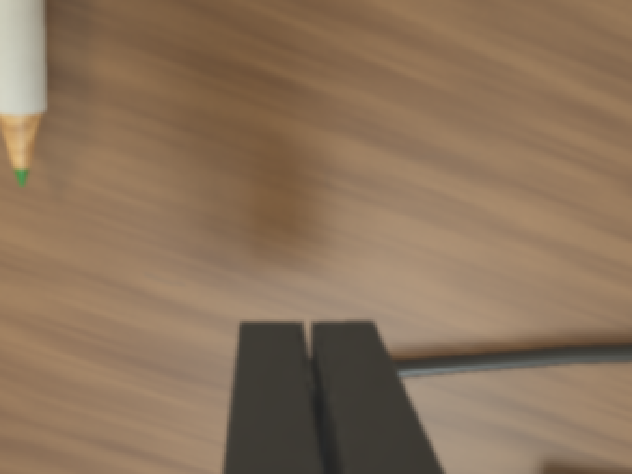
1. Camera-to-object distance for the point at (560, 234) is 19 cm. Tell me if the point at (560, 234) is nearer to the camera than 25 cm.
Yes
